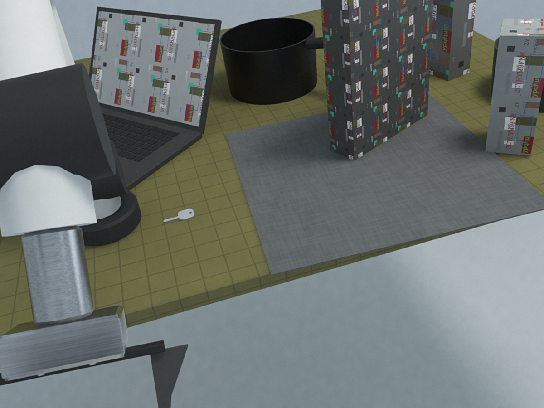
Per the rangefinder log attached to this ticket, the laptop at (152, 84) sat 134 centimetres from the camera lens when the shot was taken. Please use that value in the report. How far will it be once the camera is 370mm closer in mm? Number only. 970
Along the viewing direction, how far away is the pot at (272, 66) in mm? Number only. 1314
